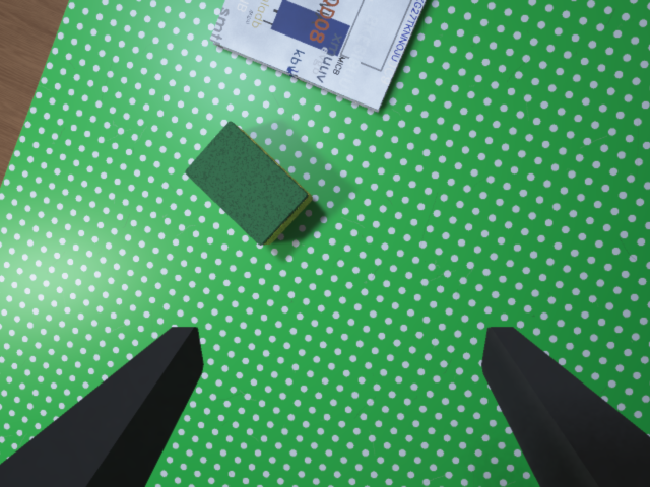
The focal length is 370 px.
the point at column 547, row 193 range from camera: 36.9 centimetres
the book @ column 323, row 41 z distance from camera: 38.6 centimetres
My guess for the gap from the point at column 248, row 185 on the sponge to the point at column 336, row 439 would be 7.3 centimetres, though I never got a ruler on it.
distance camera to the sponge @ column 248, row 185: 37.5 centimetres
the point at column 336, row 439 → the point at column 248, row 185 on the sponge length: 28.9 centimetres
